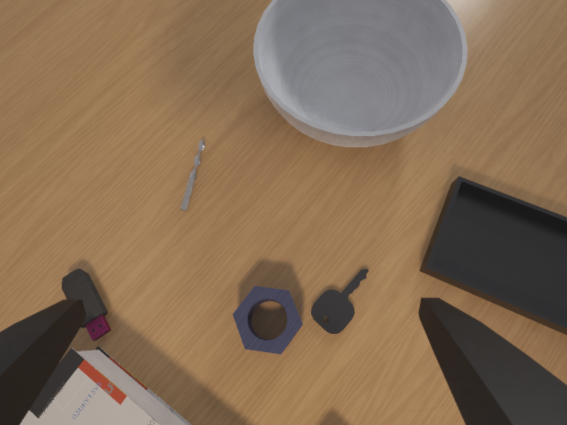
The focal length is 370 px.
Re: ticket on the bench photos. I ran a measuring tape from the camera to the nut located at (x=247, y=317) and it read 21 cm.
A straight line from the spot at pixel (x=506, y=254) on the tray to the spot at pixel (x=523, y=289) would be 2 cm long.
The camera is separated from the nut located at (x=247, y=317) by 21 cm.
